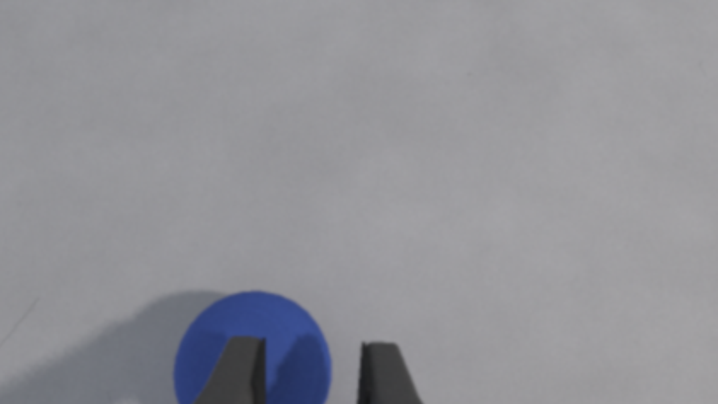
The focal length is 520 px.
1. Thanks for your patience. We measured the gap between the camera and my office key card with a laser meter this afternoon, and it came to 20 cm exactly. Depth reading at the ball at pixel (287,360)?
12.3 cm
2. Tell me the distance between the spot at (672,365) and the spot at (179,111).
19 cm
